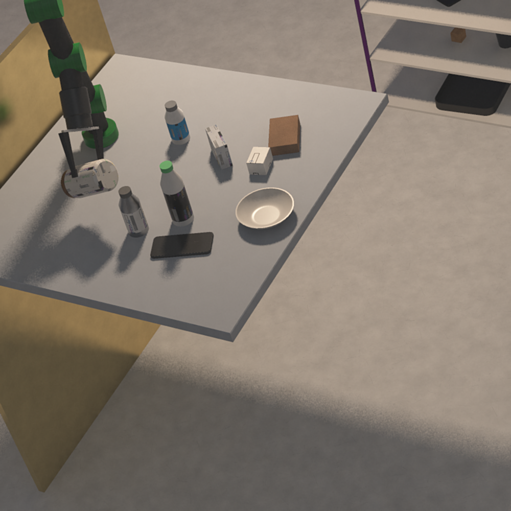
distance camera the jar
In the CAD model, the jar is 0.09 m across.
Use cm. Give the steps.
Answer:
Real size = 9.0 cm (given)
Opposite edges: (85, 163), (93, 194)
Size in the image = sqrt((93 - 85)^2 + (194 - 163)^2) = 32 px
Focal length ≈ 1520 px
Distance from the camera = focal length * real size / size in the image = 1520 * 9.0 / 32 = 427.5 cm
